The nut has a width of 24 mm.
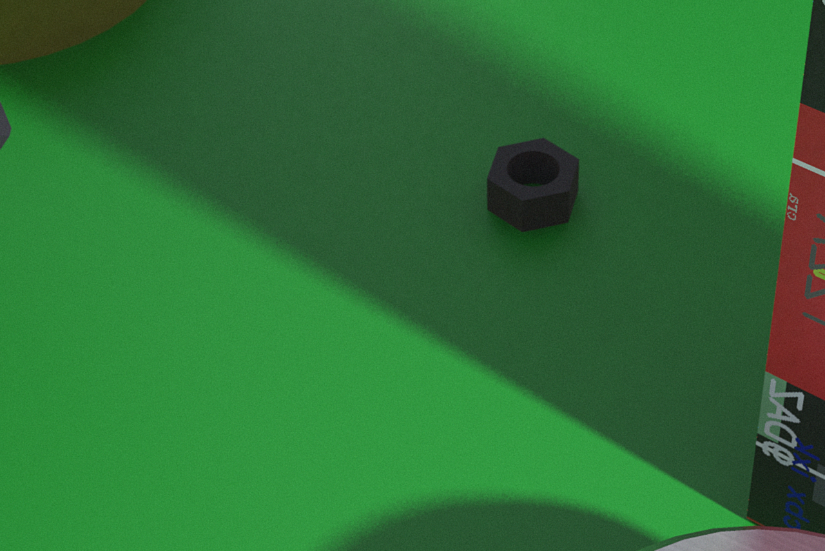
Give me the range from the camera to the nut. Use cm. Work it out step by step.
Physical size ≈ 2.4 cm (given)
Opposite edges: (487, 184), (578, 184)
Size in the image = 578 − 487 = 91 px
Focal length ≈ 2070 px
Distance = focal length × physical size / size in the image = 2070 × 2.4 / 91 = 54.6 cm
